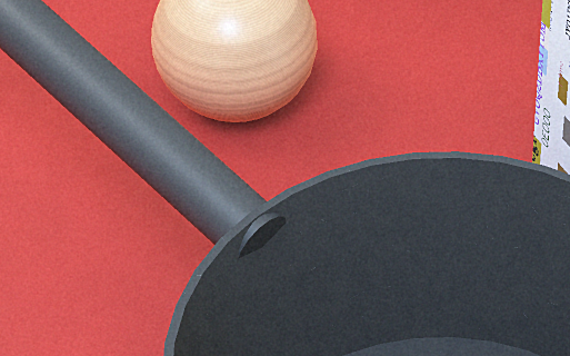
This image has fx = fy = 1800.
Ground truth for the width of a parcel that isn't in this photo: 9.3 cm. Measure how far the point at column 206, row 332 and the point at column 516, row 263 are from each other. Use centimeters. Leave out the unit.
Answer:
11.5
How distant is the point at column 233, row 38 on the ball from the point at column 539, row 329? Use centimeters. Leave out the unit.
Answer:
16.5
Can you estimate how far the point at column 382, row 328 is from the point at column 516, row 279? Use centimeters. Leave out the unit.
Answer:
5.5
